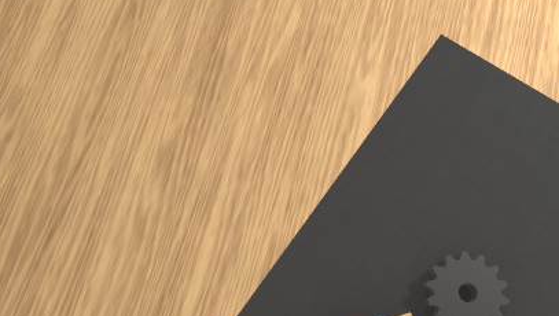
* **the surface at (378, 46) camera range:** 0.468 metres
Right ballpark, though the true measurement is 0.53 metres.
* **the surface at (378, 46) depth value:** 0.53 metres
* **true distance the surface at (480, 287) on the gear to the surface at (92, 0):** 0.447 metres
